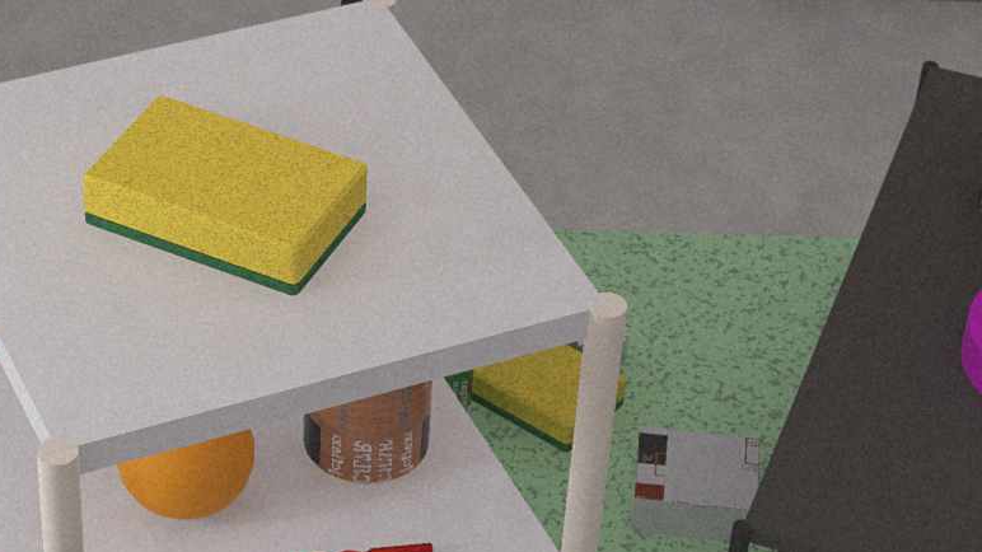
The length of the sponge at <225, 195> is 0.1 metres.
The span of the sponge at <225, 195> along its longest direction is 0.1 metres.
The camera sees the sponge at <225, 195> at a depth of 1.12 metres.
